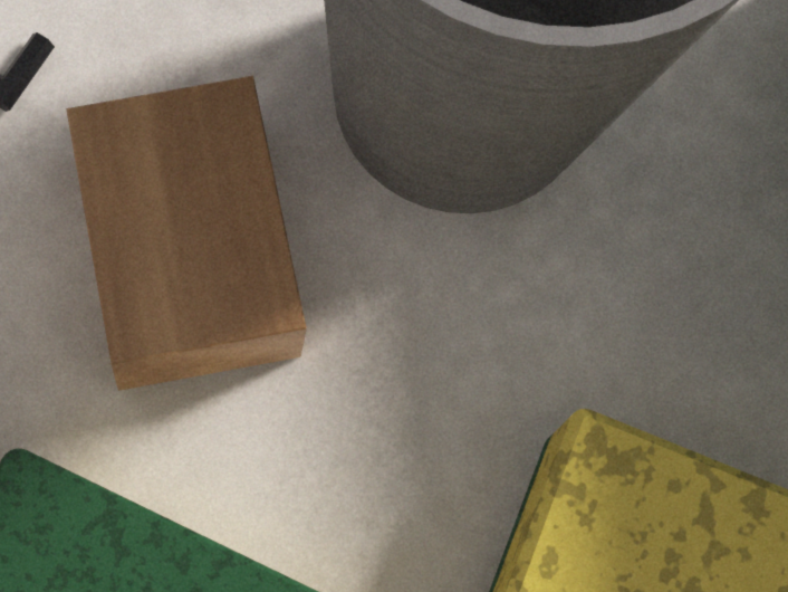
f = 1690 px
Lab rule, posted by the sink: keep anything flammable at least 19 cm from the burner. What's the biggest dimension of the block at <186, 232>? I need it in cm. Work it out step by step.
Distance from the camera ≈ 33.6 cm
Edge pixels: (162, 92), (213, 372)
Size in pixels = √((213 - 162)² + (372 - 92)²) = 285 px
Physical size = distance from the camera · size in pixels / focal length = 33.6 · 285 / 1690 = 5.7 cm
